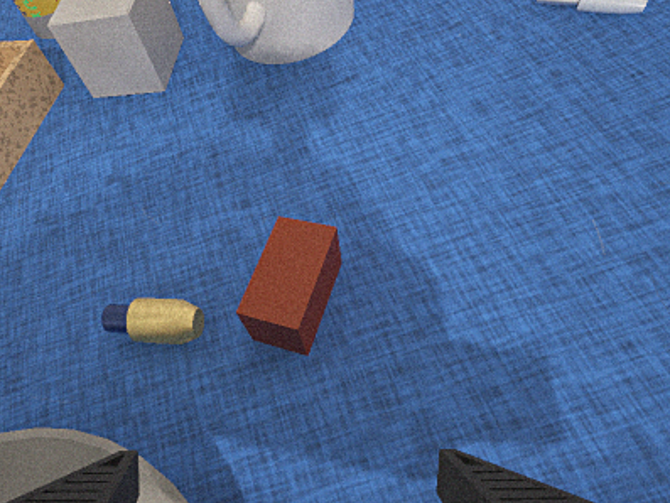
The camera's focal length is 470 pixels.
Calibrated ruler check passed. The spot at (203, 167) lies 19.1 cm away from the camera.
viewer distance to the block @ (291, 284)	13.3 cm
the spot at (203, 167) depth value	19.1 cm
